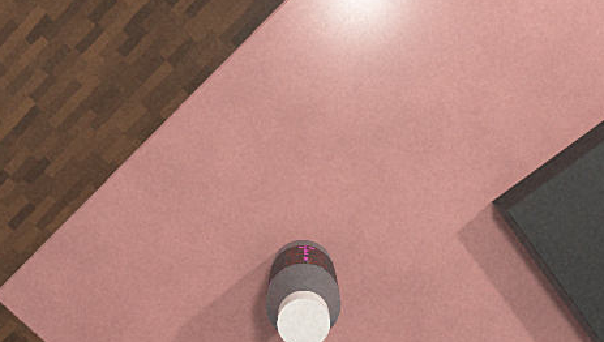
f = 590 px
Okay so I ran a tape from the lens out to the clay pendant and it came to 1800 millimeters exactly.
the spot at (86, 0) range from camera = 1317 millimeters
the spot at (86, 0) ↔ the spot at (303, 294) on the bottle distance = 1172 millimeters
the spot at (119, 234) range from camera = 427 millimeters
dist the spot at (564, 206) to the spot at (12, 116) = 1274 millimeters
